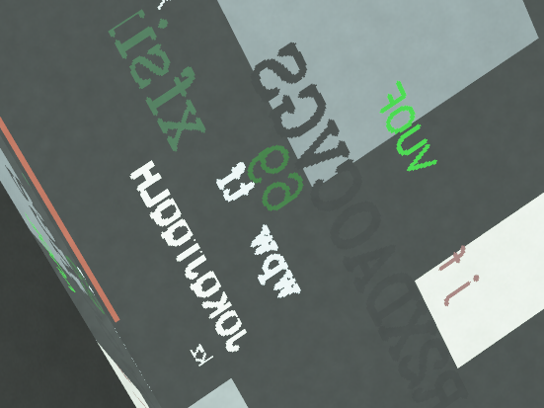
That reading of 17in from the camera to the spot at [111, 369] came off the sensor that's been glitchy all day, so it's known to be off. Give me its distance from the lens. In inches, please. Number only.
21.2
